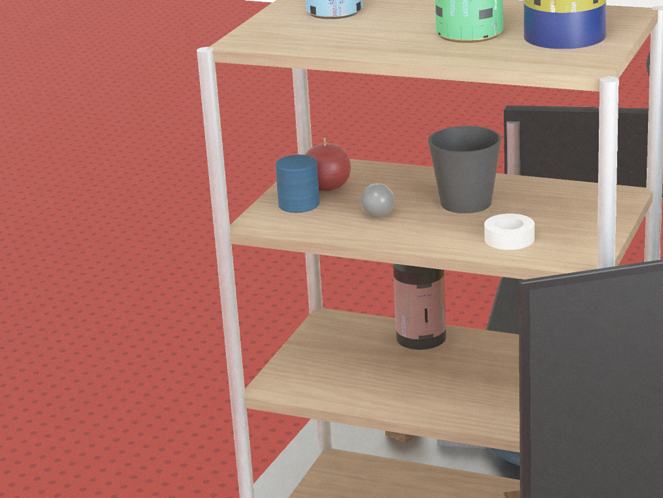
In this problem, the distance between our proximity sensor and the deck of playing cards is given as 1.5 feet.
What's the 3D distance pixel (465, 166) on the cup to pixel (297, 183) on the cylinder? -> About 0.7 feet
